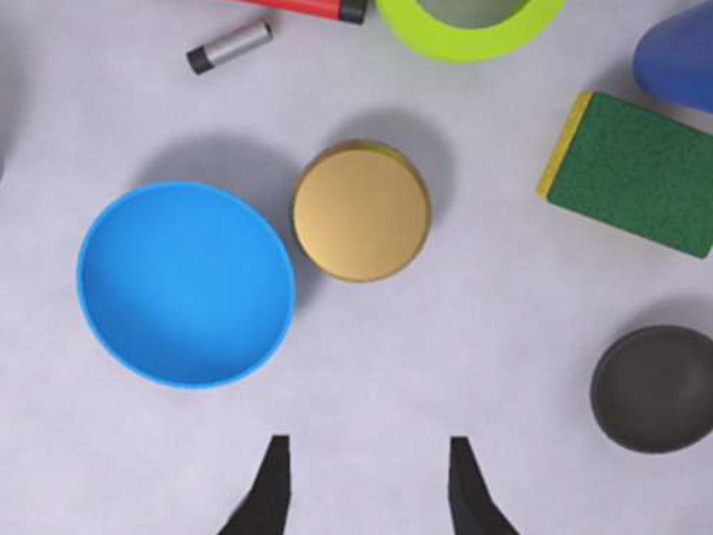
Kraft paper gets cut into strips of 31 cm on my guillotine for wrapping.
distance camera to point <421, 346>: 41 cm
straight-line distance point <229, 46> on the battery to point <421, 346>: 22.6 cm
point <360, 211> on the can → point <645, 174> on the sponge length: 16.6 cm
